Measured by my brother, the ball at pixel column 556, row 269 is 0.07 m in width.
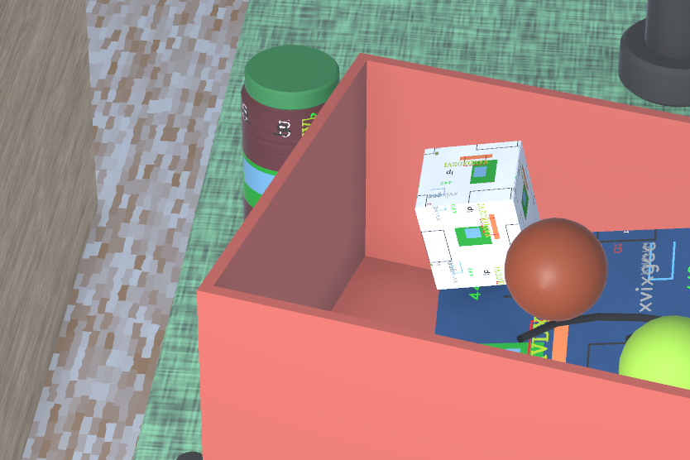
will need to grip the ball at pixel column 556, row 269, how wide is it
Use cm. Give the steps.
Actual size: about 7.0 cm (given)
There's nothing to calculate: the width is 7.0 cm.
